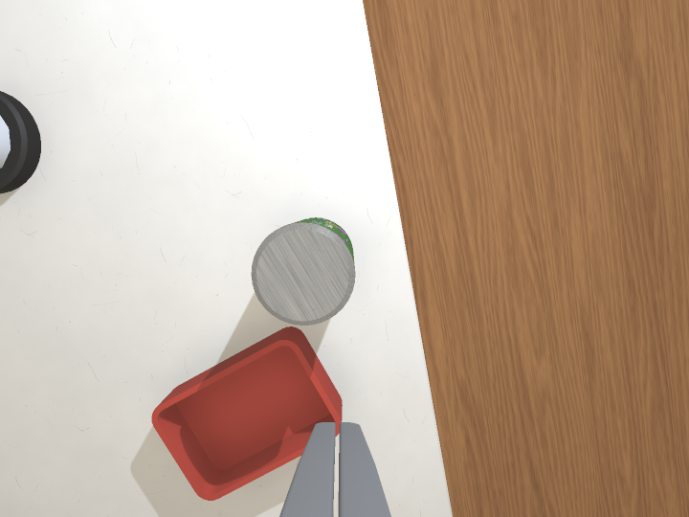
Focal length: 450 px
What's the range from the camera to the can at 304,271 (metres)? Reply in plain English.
Looks like 0.28 meters.

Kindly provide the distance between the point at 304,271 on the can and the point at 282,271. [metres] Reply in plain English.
I get 0.014 meters.

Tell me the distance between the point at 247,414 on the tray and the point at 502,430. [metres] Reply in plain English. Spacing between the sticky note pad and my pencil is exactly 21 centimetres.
About 1.043 meters.

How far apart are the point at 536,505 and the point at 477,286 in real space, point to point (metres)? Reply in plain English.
It's about 0.658 meters.

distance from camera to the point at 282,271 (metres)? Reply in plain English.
Approximately 0.28 meters.

